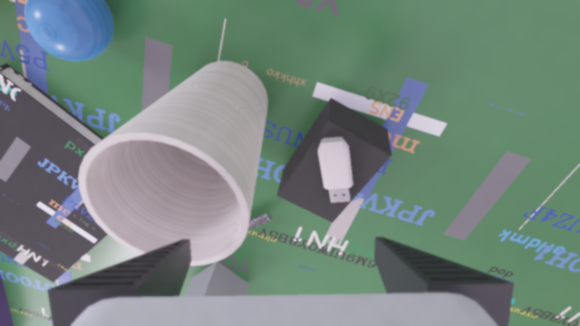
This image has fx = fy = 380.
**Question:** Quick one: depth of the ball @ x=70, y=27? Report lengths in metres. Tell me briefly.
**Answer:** I'd say 0.193m.

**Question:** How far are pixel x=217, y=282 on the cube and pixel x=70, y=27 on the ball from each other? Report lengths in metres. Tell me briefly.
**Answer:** roughly 0.229m

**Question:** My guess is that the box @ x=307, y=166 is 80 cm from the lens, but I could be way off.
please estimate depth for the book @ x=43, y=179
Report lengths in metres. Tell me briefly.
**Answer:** Looks like 0.299m.

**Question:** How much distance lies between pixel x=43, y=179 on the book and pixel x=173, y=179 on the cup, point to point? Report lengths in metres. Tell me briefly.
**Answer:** roughly 0.155m

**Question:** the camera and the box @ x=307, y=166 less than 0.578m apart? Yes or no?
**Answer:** yes

